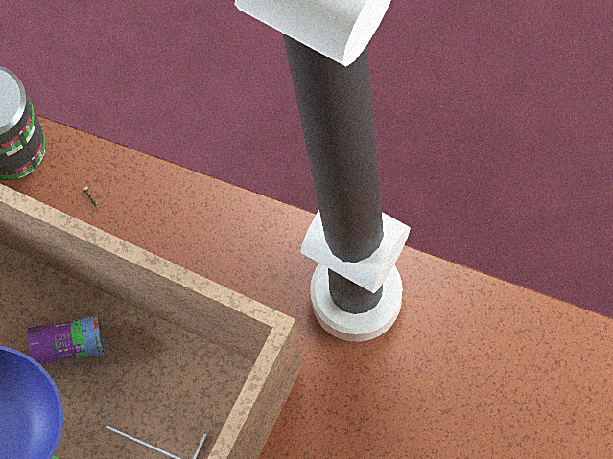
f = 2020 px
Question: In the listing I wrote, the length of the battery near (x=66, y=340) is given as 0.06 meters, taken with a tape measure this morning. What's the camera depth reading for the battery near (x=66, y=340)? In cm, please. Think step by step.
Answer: Actual size ≈ 6.0 cm (your figure)
Endpoints: (29, 346), (102, 334)
Apparent size = √((102 − 29)² + (346 − 334)²) = 74 px
Distance = focal length × actual size / apparent size = 2020 × 6.0 / 74 = 163.8 cm
